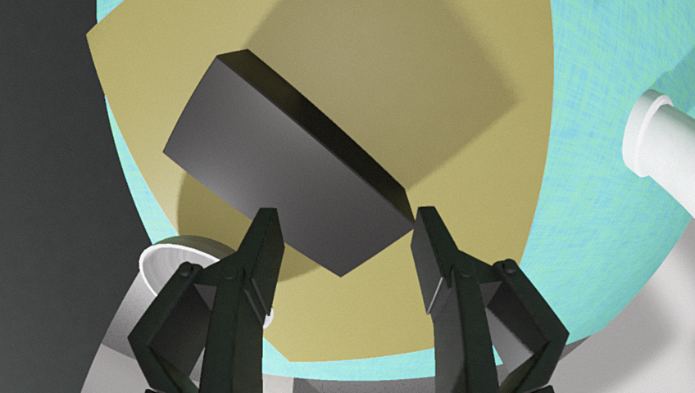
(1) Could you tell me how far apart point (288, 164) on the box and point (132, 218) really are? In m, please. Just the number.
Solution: 0.683
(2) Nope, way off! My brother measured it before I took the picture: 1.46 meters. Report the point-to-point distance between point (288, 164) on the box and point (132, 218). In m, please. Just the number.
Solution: 1.46
